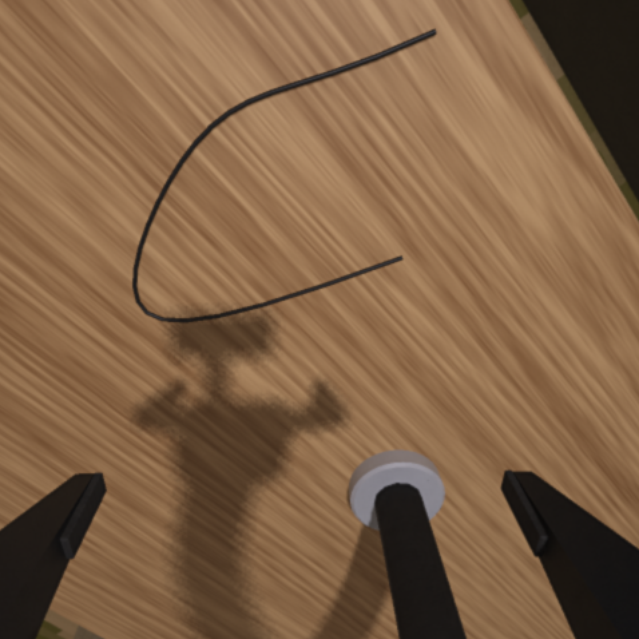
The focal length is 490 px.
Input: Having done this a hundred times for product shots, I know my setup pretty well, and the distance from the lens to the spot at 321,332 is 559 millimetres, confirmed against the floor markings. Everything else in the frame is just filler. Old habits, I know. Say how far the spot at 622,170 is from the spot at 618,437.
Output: about 1313 millimetres
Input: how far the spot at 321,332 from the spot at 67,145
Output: about 319 millimetres
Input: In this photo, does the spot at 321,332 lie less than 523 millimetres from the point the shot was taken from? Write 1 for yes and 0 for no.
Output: 0
